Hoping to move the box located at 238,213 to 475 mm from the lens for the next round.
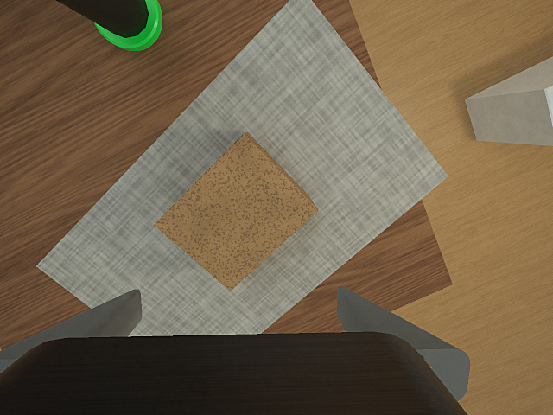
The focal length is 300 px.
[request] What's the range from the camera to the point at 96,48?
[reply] 439 mm
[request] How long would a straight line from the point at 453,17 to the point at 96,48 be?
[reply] 1458 mm
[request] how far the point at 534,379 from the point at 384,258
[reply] 2110 mm
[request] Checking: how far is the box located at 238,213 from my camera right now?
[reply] 416 mm
